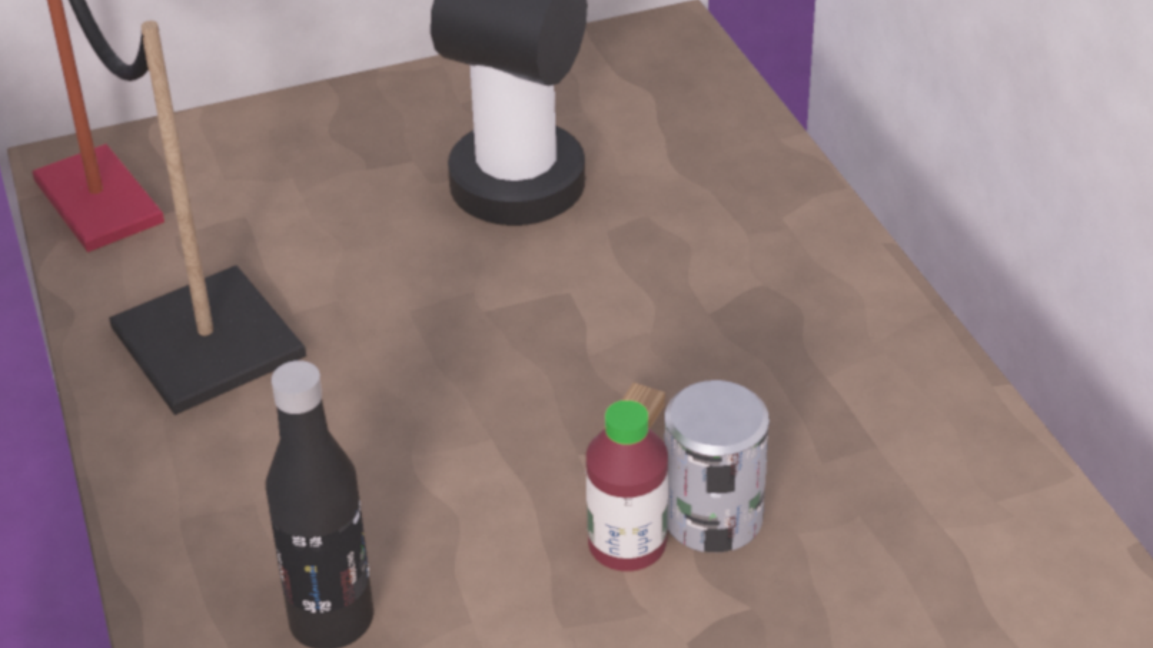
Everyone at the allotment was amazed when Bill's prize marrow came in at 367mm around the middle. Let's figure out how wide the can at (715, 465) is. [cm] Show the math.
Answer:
Depth ≈ 130.3 cm
Opposite edges: (668, 467), (766, 467)
Size in the image = 766 - 668 = 98 px
Focal length ≈ 1830 px
Actual size = depth × size in the image / focal length = 130.3 × 98 / 1830 = 7.0 cm
